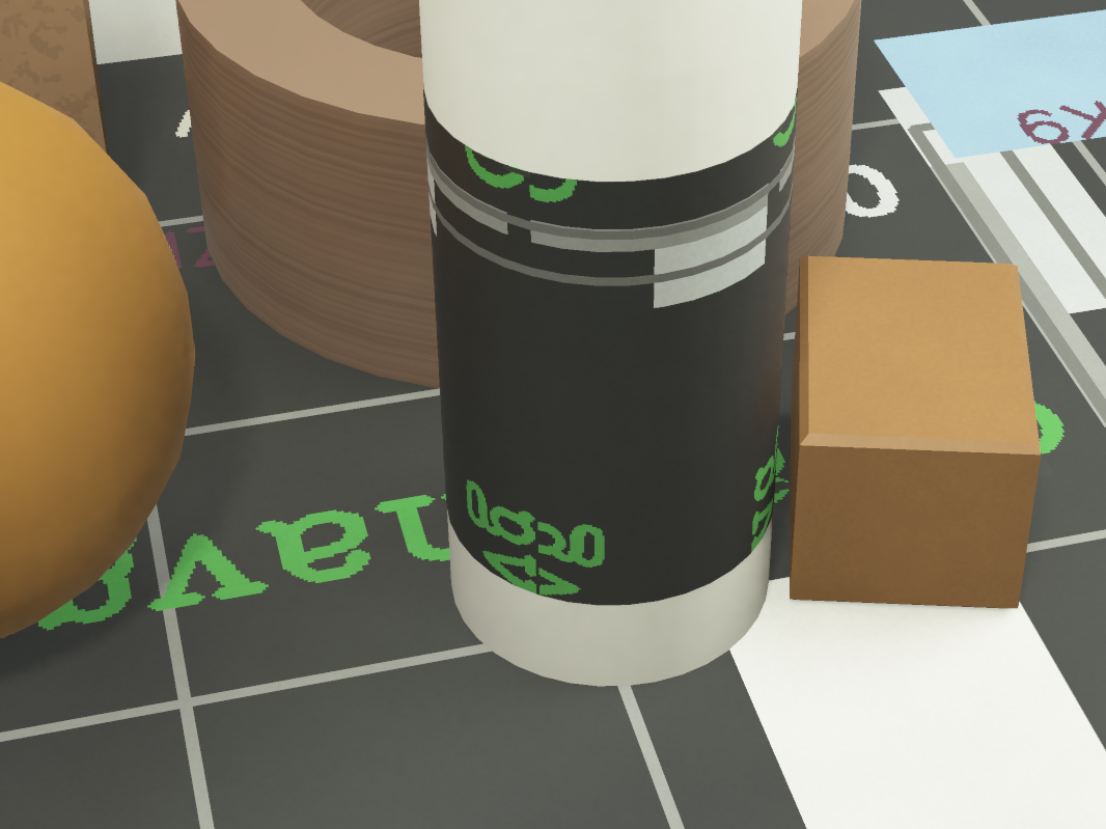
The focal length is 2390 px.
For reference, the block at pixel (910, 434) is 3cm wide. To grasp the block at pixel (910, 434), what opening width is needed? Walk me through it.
Real size = 3.0 cm (your figure)
There's nothing to calculate: the width is 3.0 cm.
